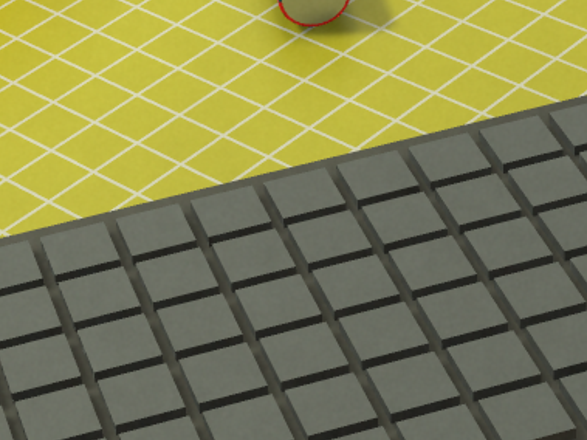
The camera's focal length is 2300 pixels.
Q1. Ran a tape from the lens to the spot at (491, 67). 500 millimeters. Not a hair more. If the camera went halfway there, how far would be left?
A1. 250 millimeters

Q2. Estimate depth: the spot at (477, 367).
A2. 401 millimeters

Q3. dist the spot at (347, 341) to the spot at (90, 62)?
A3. 128 millimeters

